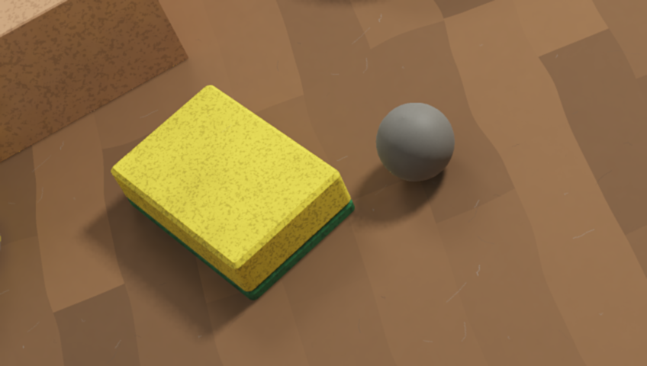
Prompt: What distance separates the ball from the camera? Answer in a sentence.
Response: The ball sits about 76.6 centimeters away.

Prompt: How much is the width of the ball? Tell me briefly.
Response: 3.5 centimeters

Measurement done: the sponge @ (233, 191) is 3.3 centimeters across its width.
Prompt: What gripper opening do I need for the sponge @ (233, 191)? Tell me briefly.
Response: 3.3 centimeters wide.

